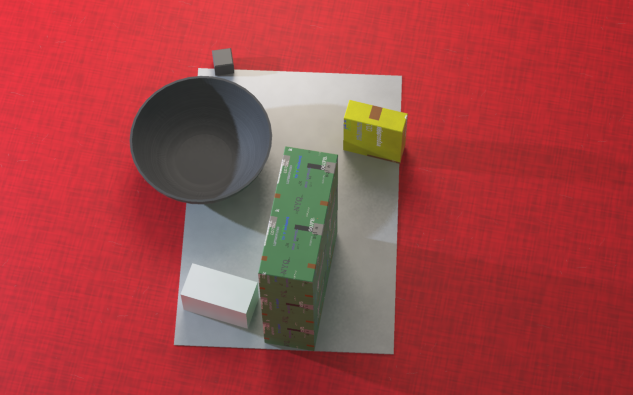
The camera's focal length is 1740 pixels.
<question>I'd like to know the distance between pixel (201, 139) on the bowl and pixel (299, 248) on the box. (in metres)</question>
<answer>0.35 metres</answer>
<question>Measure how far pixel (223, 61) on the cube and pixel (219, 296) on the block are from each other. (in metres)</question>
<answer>0.34 metres</answer>
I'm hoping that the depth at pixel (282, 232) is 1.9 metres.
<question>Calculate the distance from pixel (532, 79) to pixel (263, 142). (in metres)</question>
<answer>0.37 metres</answer>
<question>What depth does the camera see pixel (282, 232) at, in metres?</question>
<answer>1.94 metres</answer>
